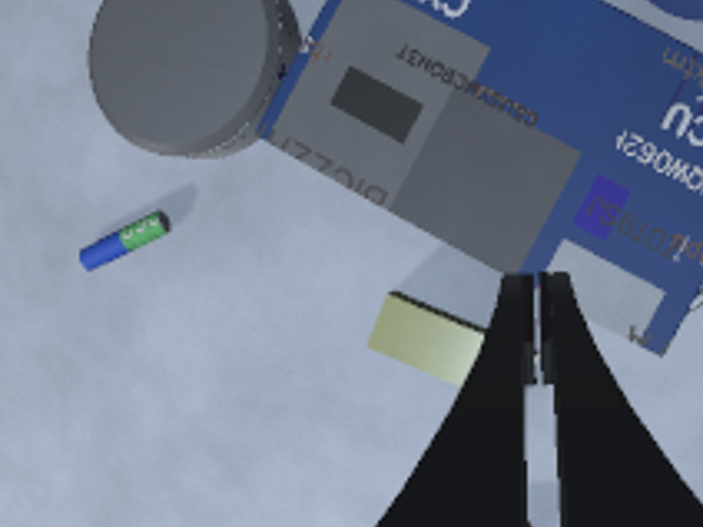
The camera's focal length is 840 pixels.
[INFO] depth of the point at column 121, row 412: 0.37 m
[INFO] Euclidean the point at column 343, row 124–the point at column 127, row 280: 0.152 m
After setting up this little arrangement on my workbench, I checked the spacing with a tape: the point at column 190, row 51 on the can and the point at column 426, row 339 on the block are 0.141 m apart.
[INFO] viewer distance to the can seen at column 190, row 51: 0.311 m
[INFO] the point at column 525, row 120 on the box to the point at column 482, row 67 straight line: 0.021 m
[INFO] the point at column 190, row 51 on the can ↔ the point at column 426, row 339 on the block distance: 0.141 m
